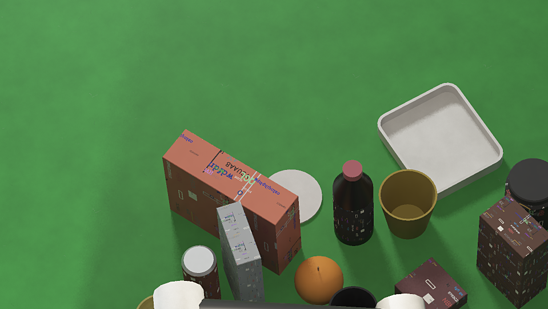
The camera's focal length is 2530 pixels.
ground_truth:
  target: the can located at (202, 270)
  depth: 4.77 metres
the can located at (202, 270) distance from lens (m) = 4.77
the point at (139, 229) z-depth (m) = 5.01
